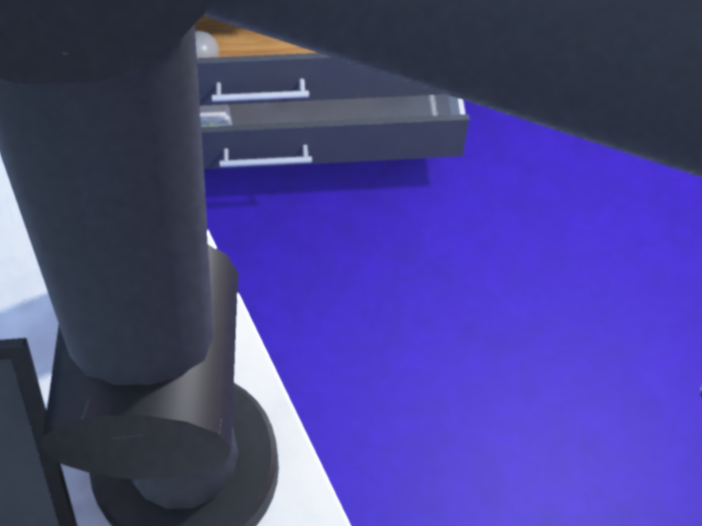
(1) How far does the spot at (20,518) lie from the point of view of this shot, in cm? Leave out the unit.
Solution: 66.1
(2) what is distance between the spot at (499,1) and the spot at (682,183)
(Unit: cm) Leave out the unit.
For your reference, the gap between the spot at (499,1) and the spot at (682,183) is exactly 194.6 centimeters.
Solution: 194.6
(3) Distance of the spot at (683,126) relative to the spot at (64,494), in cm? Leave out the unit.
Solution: 49.4
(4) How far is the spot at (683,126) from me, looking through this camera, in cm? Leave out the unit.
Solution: 37.4
